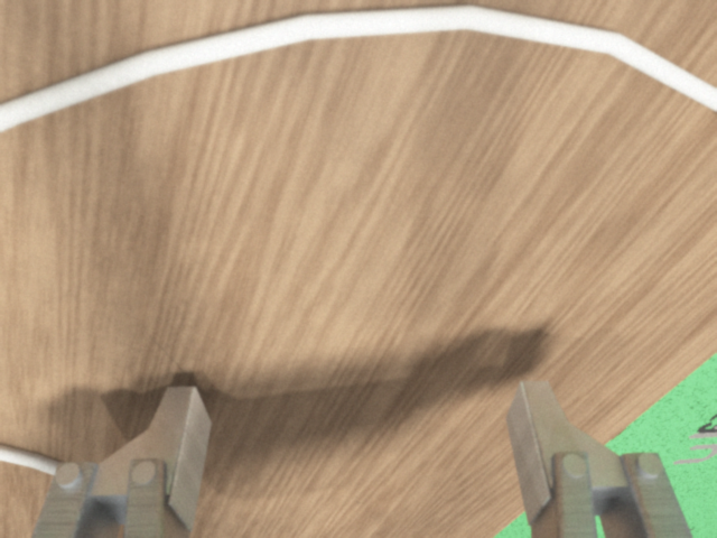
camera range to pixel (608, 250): 0.128 metres
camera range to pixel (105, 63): 0.079 metres
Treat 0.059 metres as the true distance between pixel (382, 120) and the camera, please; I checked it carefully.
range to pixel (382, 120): 0.059 metres
